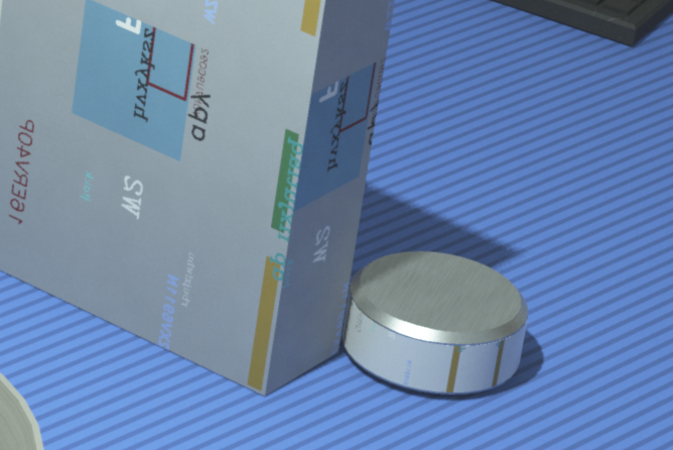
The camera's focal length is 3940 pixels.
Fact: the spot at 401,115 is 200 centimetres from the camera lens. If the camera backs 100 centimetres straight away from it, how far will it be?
300 centimetres
